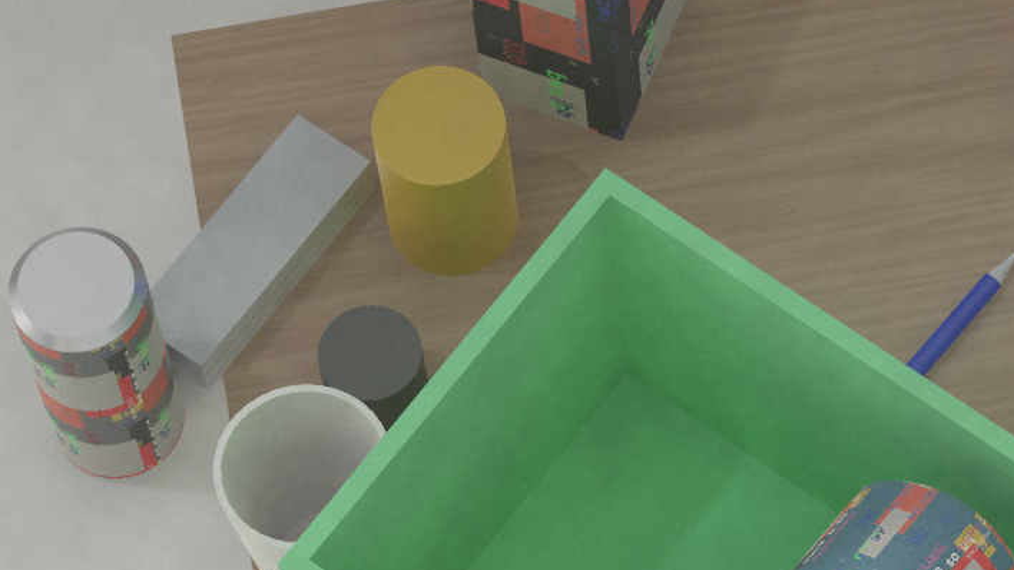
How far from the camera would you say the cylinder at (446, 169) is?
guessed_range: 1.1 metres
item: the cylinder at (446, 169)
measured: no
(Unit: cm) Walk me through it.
Physical size ≈ 5.3 cm
Edge pixels: (380, 180), (510, 161)
Size in pixels = sqrt((510 - 380)^2 + (180 - 161)^2) = 131 px
Focal length ≈ 5150 px
Distance from the camera = focal length * physical size / size in pixels = 5150 * 5.3 / 131 = 208.4 cm
